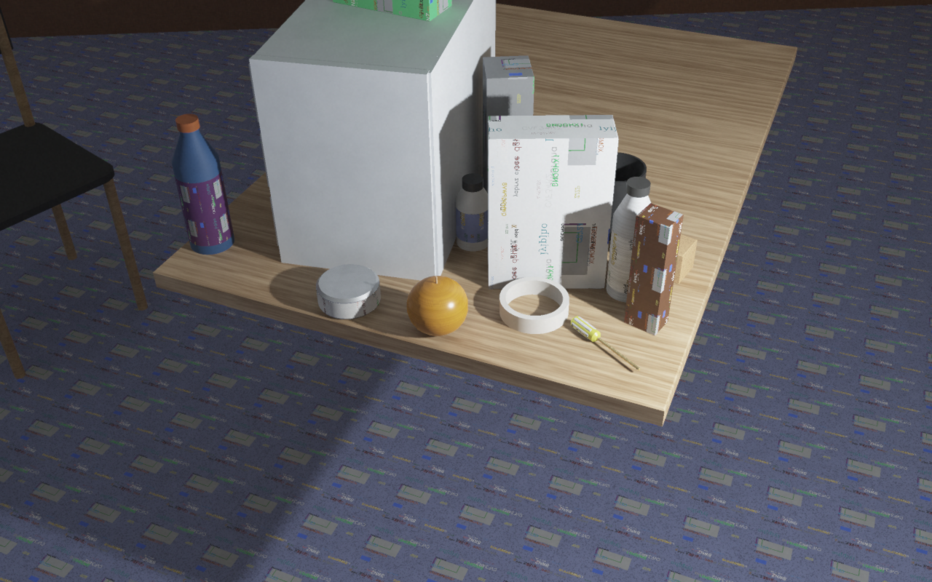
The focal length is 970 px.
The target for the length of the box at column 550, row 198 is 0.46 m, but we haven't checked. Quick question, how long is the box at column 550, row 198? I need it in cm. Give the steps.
Distance from the camera ≈ 127.9 cm
Endpoints: (553, 116), (553, 280)
Size in pixels = 280 − 116 = 164 px
Physical size = distance from the camera × size in pixels / focal length = 127.9 × 164 / 970 = 21.6 cm
